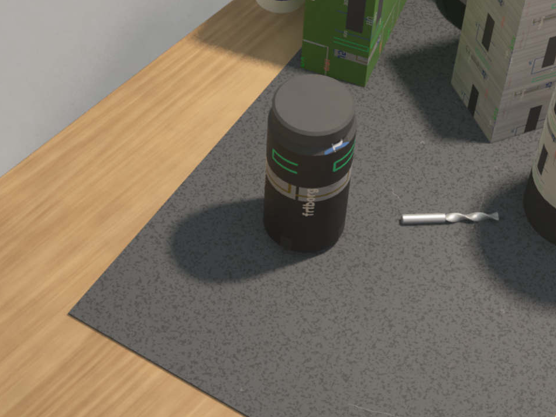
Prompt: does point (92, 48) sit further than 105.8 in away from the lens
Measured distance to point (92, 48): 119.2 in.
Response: Yes

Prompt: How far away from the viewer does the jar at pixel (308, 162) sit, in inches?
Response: Approx. 48.9 in

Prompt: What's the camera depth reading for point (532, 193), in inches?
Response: Approx. 54 in

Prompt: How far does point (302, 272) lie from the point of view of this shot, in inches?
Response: Approx. 53 in

